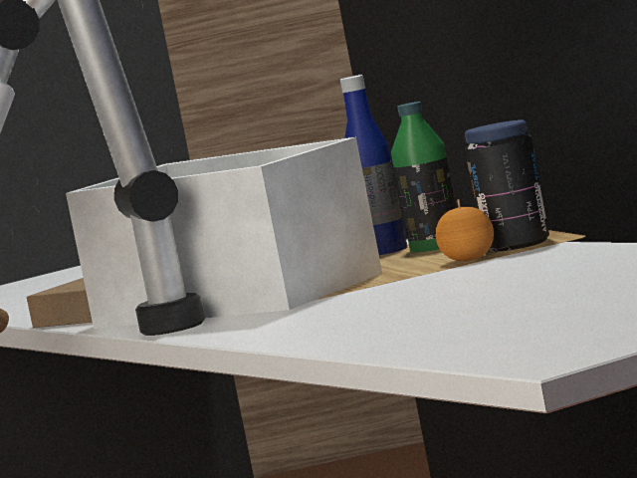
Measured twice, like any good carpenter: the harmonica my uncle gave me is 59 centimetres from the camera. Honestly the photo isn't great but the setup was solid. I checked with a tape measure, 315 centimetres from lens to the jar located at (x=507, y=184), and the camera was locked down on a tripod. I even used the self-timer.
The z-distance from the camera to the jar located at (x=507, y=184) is 315 centimetres.
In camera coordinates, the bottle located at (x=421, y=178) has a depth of 330 centimetres.
